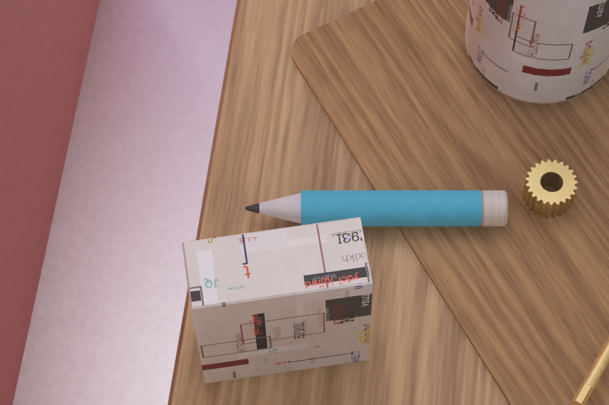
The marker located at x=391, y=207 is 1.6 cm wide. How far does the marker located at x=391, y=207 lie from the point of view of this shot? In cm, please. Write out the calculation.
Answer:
Physical size ≈ 1.6 cm (given)
Edge pixels: (376, 190), (376, 225)
Size in the image = 225 − 190 = 35 px
Focal length ≈ 1600 px
Distance from the camera = focal length × physical size ÷ size in the image = 1600 × 1.6 ÷ 35 = 73.1 cm
